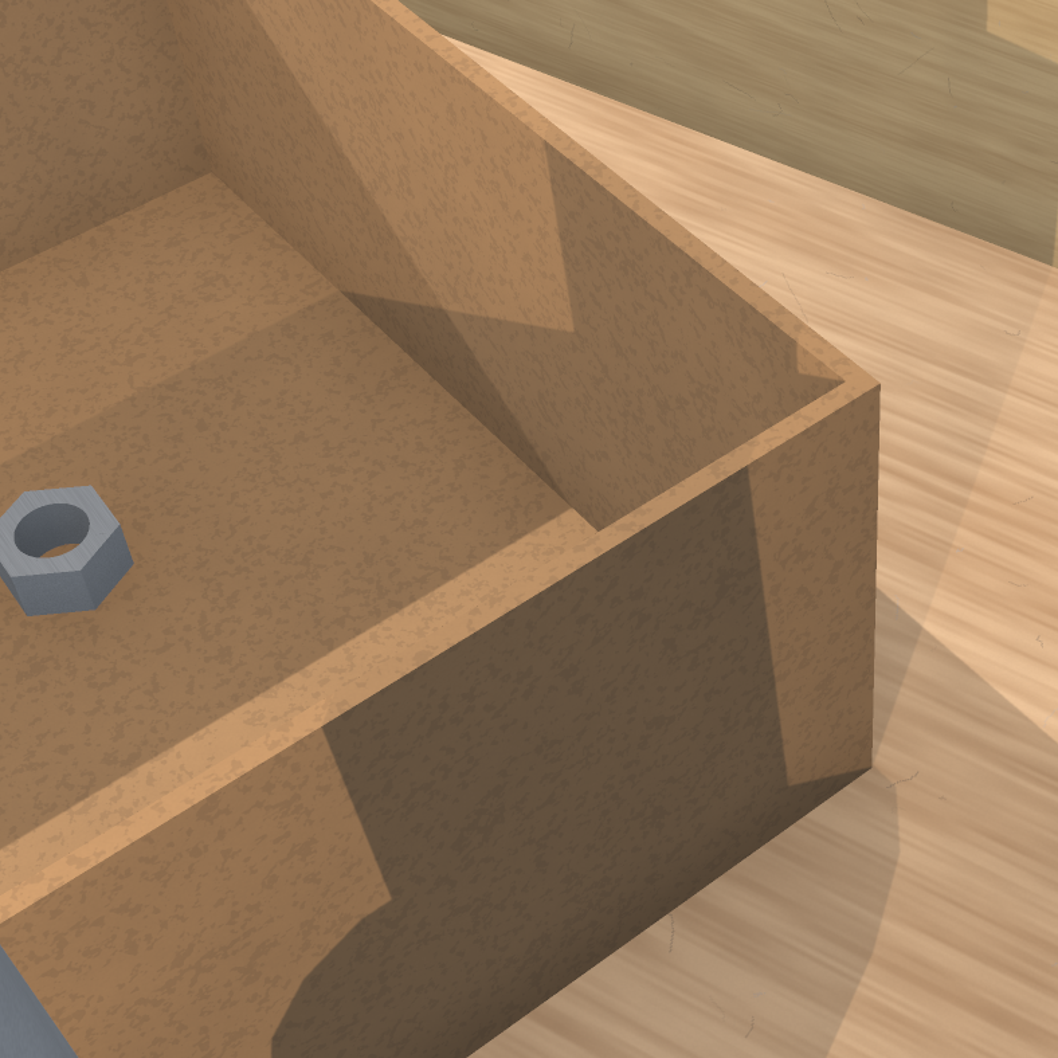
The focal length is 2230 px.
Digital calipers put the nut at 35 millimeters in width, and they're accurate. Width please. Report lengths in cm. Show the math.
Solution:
Real span = 3.5 cm, as given
Answer: 3.5 cm
